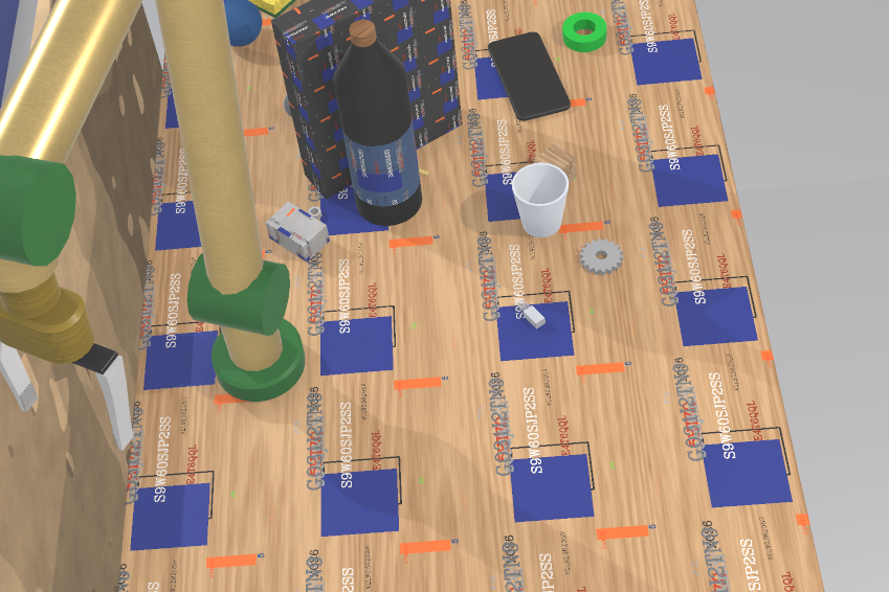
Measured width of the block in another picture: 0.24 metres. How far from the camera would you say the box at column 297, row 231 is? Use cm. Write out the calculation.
Real size ≈ 5.1 cm
Edge pixels: (287, 248), (308, 214)
Size in pixels = √((308 - 287)² + (248 - 214)²) = 40 px
Focal length ≈ 1550 px
Distance from the camera = focal length × real size / size in pixels = 1550 × 5.1 / 40 = 197.6 cm
